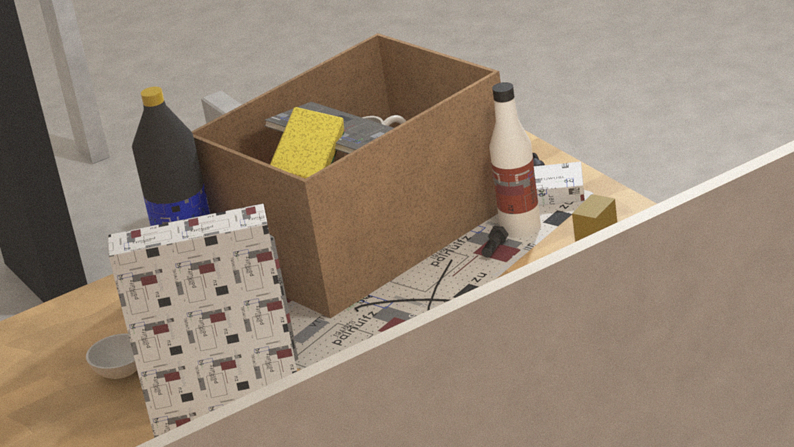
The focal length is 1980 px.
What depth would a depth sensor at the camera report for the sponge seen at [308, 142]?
2.78 m
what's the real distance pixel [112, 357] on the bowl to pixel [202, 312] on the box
0.37 m
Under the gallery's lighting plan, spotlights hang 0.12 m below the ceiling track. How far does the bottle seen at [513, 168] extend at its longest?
0.24 m
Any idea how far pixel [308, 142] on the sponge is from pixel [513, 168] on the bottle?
0.3 m
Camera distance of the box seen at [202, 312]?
2.42 m
